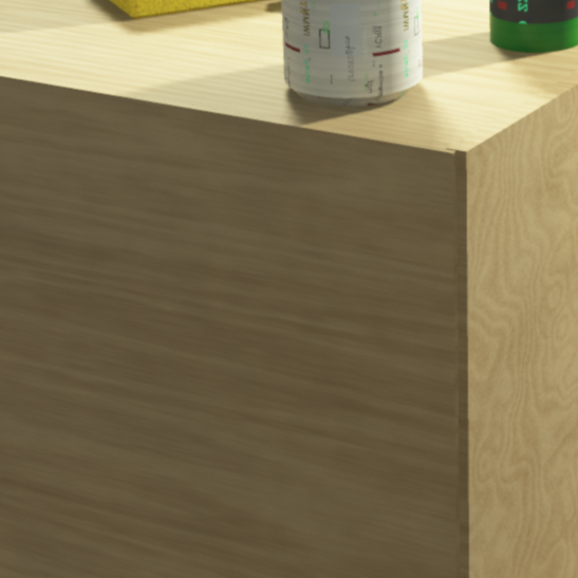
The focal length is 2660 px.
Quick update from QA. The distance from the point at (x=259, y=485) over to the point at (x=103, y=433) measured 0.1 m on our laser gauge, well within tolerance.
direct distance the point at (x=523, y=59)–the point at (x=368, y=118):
0.12 m
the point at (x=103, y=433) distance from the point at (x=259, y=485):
0.1 m
